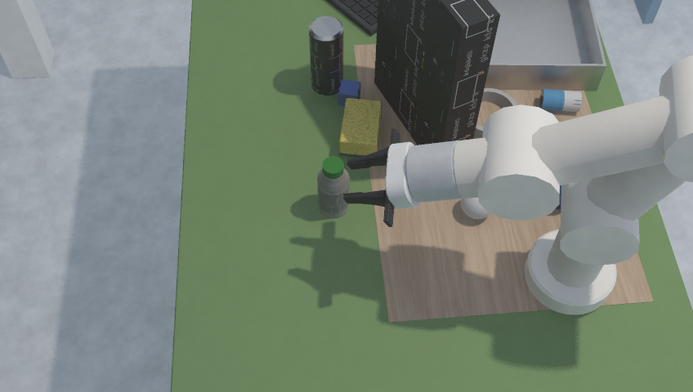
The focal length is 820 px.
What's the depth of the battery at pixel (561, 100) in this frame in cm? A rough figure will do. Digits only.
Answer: 130
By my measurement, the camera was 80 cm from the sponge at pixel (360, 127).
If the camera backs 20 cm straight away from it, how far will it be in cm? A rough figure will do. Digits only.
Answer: 100
